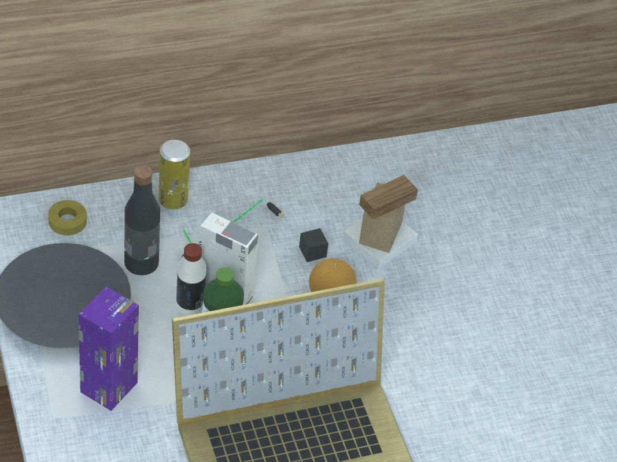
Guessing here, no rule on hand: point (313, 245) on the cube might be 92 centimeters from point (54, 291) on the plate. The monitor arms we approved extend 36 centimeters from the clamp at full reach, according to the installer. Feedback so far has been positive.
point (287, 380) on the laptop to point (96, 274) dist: 41 centimeters
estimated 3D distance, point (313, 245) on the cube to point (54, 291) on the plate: 46 centimeters
